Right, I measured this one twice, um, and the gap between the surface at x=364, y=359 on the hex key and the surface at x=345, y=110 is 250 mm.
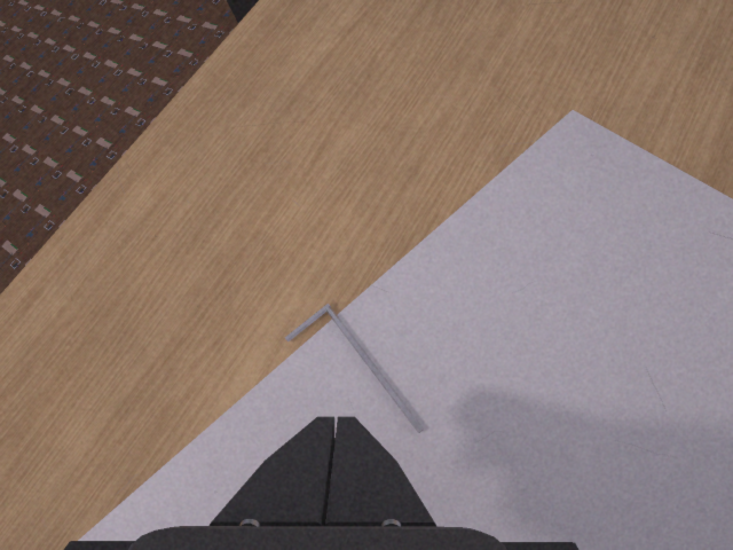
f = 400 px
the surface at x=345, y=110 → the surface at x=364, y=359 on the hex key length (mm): 250
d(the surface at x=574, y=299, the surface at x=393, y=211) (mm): 154
